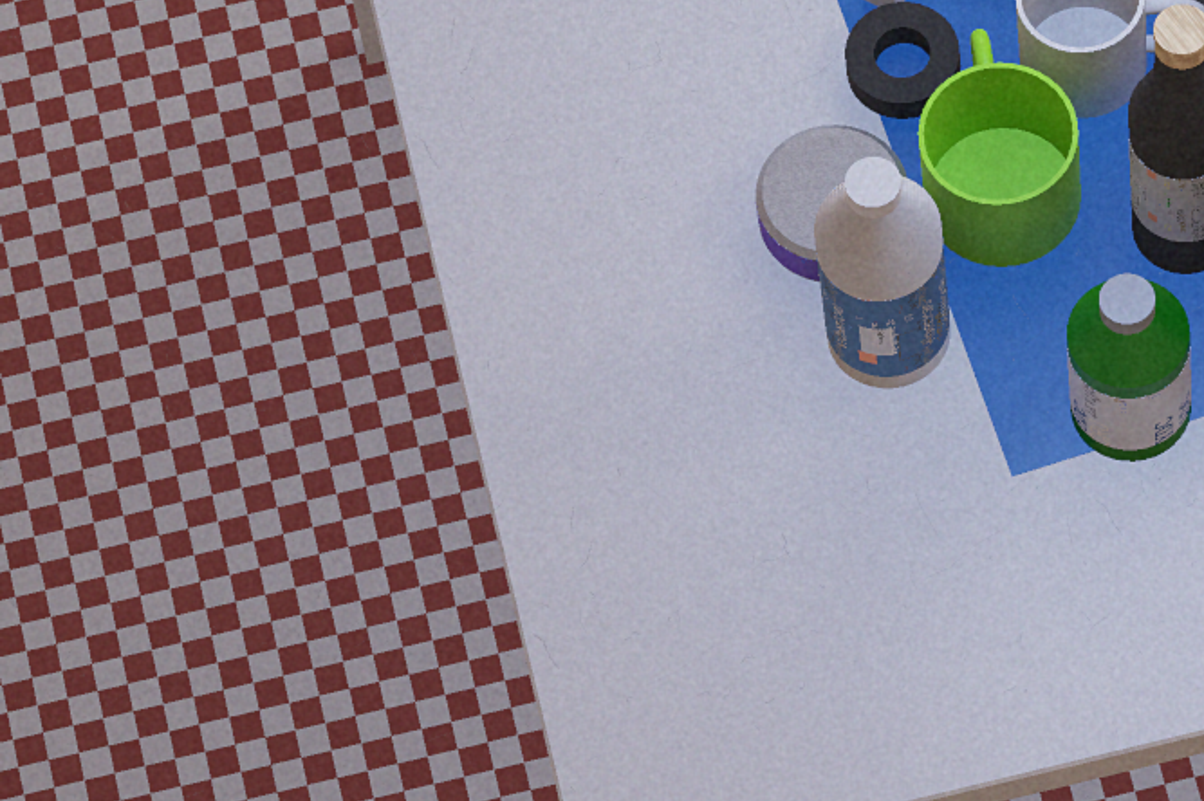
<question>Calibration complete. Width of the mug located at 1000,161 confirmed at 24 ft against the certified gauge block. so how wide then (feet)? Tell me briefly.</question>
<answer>That 24 ft doesn't fit this picture. I'd estimate 0.3 ft.</answer>
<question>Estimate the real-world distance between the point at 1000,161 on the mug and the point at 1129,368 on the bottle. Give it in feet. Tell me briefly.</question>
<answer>They're about 0.7 ft apart.</answer>
